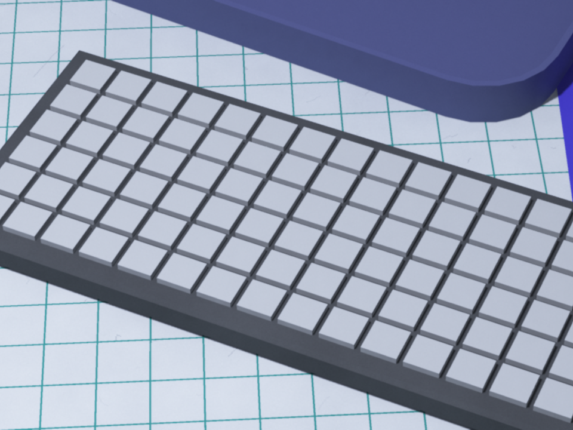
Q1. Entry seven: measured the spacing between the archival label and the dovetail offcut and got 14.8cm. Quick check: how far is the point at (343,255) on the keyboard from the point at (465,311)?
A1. about 6cm

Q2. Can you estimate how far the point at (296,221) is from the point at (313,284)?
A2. about 4cm

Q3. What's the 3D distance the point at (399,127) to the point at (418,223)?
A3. about 8.1cm

